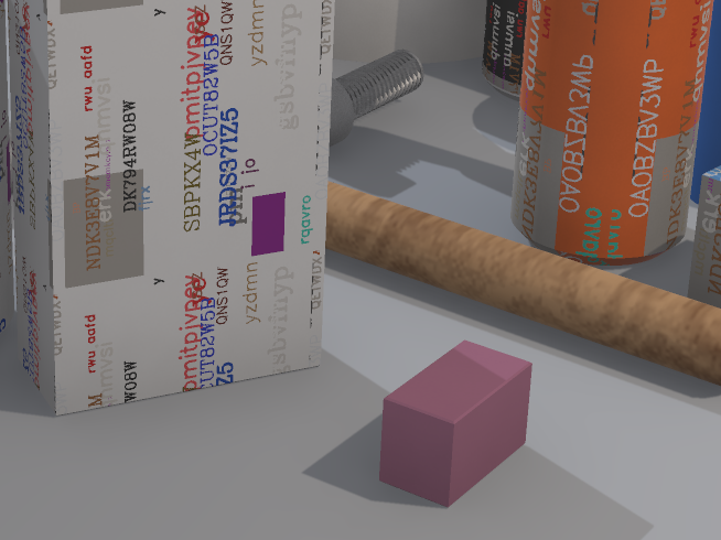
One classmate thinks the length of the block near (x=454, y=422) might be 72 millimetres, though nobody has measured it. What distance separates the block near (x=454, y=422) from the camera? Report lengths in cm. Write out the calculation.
Physical size ≈ 5.9 cm
Opposite edges: (382, 481), (526, 361)
Size in the image = sqrt((526 - 382)^2 + (481 - 361)^2) = 187 px
Focal length ≈ 2030 px
Distance = focal length * physical size / size in the image = 2030 * 5.9 / 187 = 64.0 cm
